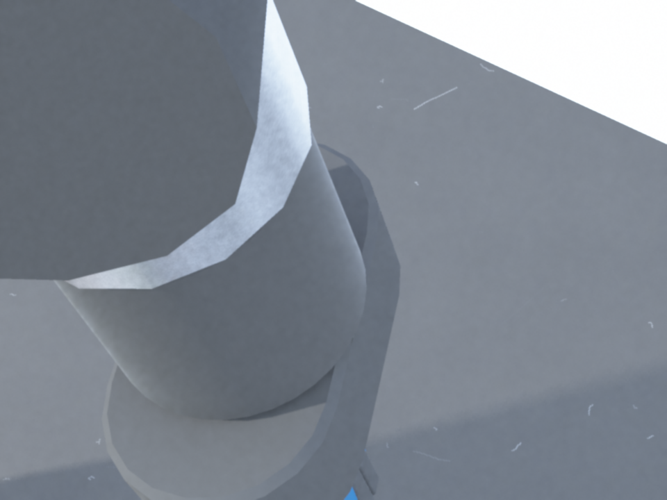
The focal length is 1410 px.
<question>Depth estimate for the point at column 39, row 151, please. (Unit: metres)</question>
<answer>Approx. 0.206 metres.</answer>
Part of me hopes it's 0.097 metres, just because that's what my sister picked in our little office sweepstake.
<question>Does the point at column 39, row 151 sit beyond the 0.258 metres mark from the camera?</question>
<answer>No.</answer>
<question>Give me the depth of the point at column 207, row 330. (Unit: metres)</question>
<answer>Approx. 0.284 metres.</answer>
